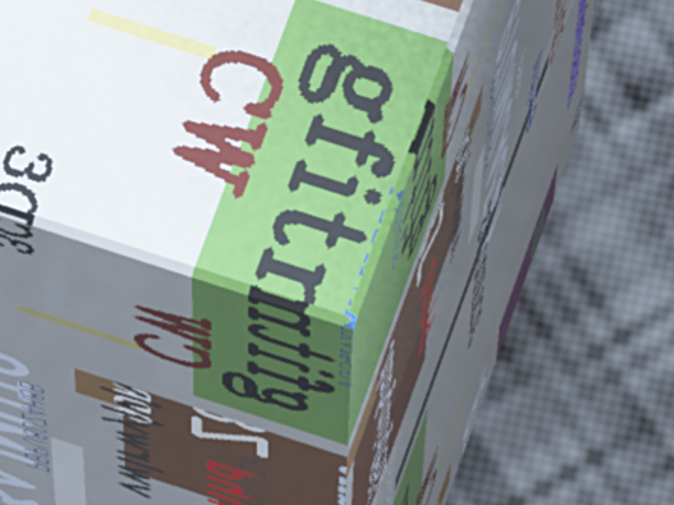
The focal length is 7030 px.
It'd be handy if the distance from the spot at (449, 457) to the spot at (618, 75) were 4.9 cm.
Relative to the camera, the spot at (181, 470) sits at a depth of 70.2 cm.
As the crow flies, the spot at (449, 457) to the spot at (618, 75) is 6 cm.
